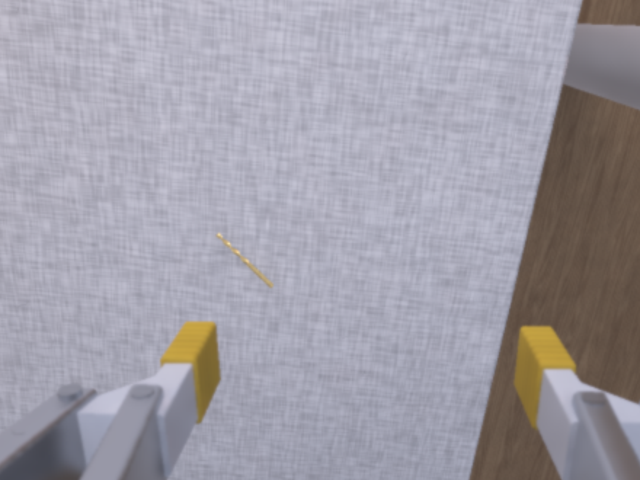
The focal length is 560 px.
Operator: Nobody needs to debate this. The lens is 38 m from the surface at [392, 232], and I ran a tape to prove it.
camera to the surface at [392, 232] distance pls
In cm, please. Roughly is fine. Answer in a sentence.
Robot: It looks closer to 38 cm, so I'd double-check that 38 m.
